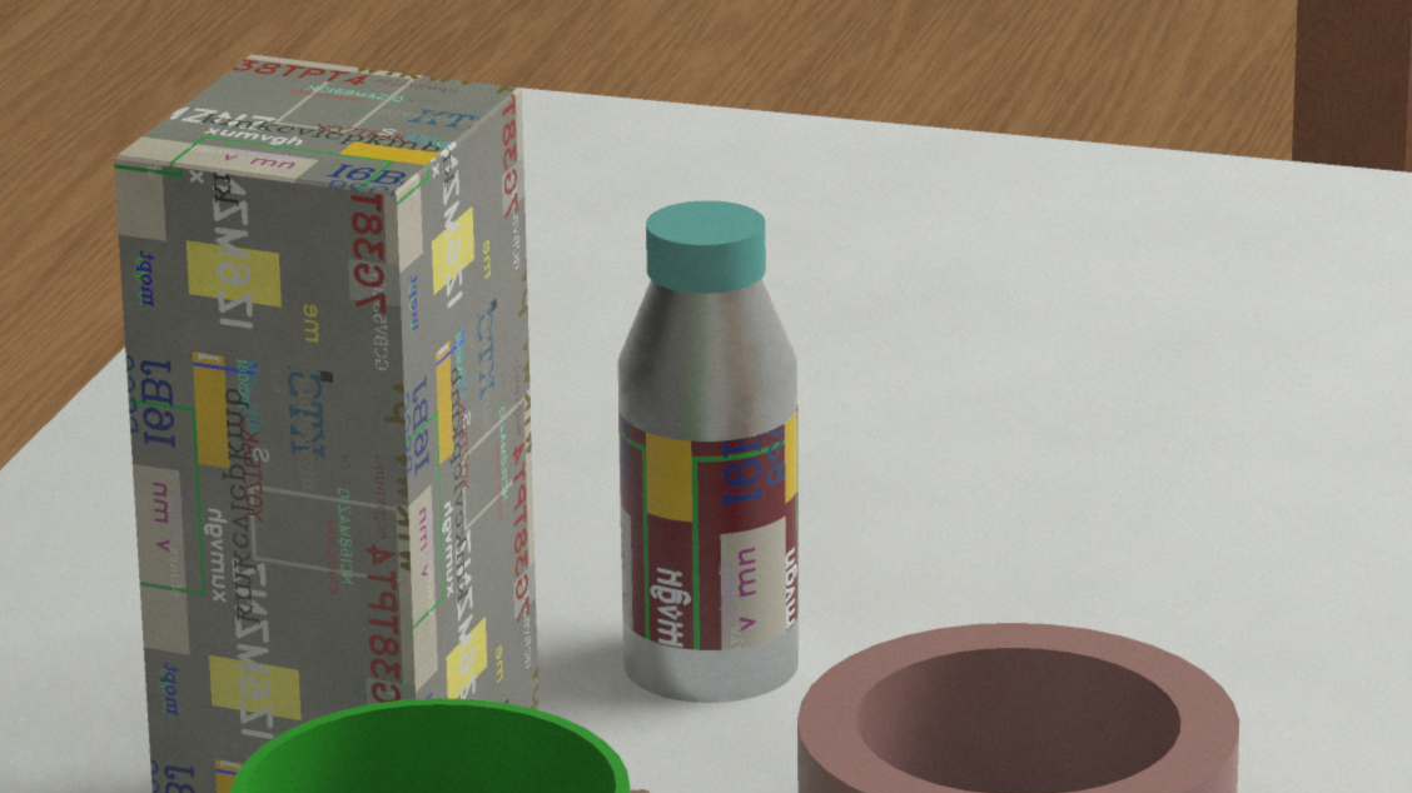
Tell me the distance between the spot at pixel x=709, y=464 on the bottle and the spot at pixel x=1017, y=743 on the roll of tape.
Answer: 0.4ft or so.
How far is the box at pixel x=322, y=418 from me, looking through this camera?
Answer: It's about 4ft away.
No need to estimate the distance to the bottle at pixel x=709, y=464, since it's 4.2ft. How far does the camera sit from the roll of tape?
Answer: Depth: 4.1ft.
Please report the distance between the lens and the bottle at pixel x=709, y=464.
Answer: The depth is 4.2ft.
